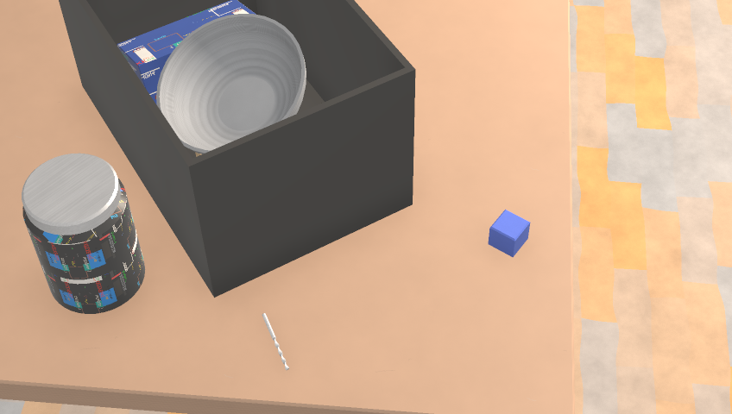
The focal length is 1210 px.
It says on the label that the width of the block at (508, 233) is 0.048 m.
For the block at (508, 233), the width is 0.048 m.
